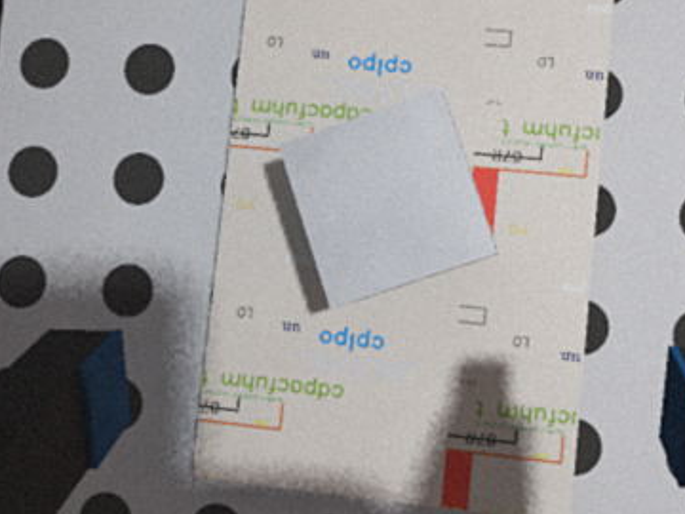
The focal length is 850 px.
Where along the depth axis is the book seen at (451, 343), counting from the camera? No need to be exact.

Approximately 33 centimetres.

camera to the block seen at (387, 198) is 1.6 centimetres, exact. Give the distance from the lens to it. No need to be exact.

1.6 centimetres can't be right. It looks like about 28 centimetres.

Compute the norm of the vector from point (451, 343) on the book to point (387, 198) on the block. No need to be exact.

Approximately 8 centimetres.

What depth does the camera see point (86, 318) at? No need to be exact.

Approximately 37 centimetres.

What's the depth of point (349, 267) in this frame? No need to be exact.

Approximately 28 centimetres.

